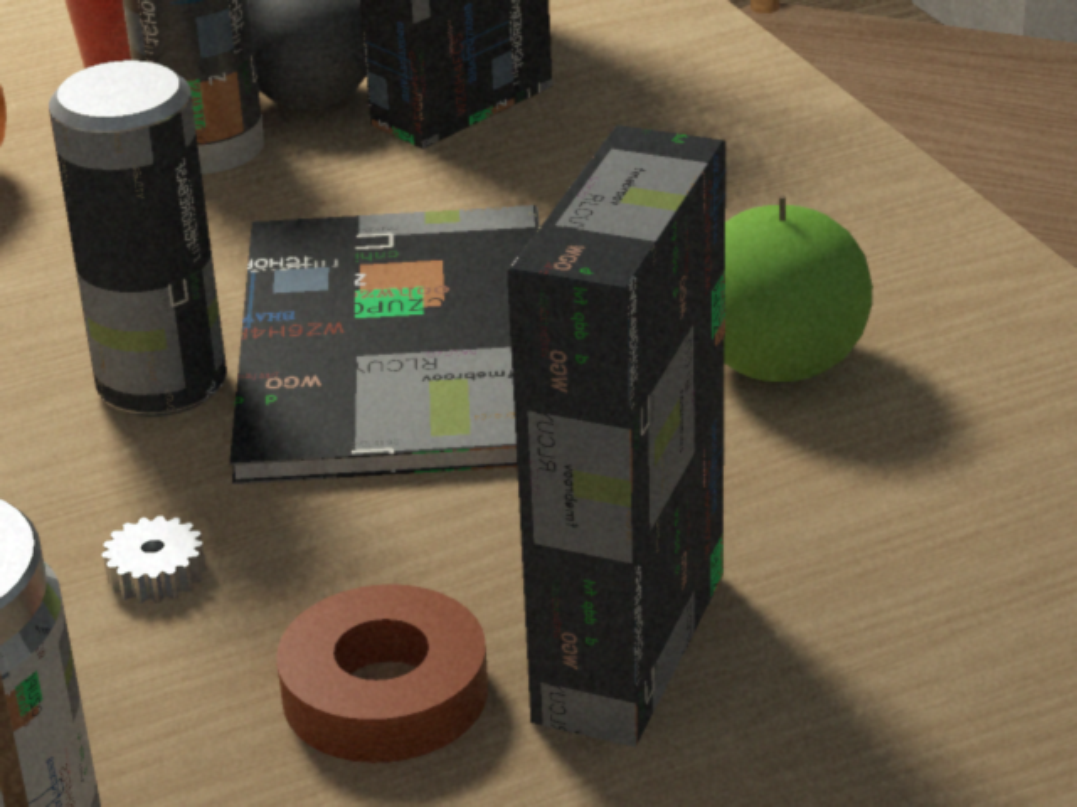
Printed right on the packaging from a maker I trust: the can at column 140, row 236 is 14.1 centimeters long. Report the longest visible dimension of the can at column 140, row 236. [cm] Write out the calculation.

Real span ≈ 14.1 cm, as given
Answer: 14.1 cm
